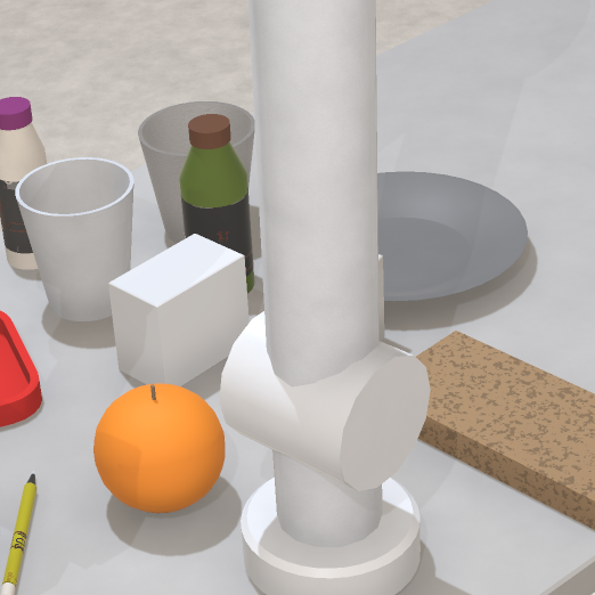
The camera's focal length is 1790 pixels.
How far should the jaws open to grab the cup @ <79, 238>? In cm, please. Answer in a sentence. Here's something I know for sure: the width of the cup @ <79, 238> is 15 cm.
For the cup @ <79, 238>, the width is 15 cm.

